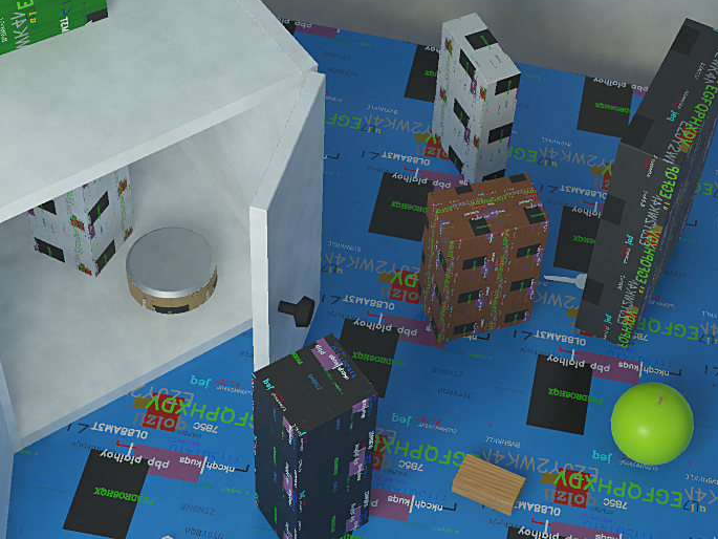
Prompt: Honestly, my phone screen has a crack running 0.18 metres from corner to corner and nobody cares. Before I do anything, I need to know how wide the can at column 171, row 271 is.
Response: 0.08 metres

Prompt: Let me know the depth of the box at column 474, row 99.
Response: 1.63 metres

